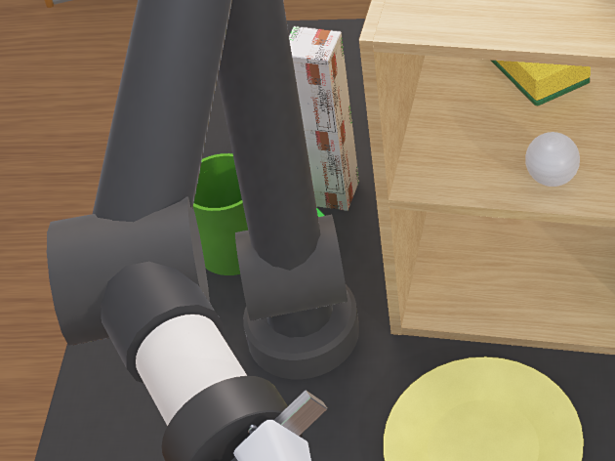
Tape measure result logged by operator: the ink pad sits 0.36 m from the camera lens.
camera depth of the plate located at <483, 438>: 1.024 m
